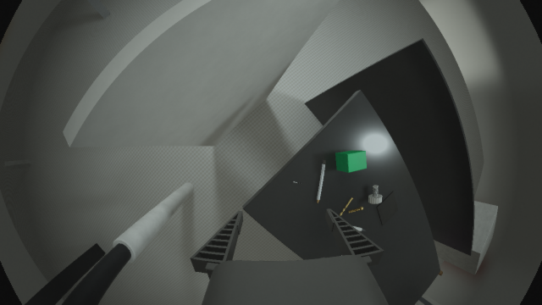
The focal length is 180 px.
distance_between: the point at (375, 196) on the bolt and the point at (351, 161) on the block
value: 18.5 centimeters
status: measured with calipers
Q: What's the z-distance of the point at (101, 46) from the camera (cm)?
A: 102.4 centimeters
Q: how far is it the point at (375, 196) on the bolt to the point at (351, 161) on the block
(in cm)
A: 18.5 centimeters
